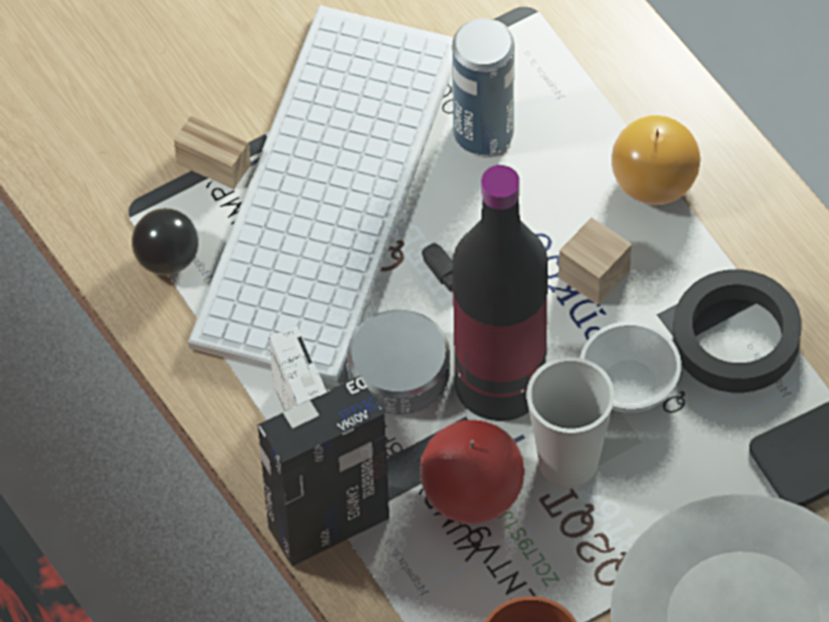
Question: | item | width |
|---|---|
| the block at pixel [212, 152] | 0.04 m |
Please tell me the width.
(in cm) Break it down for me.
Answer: Actual size: about 4.0 cm (as stated)
So the width is 4.0 cm.
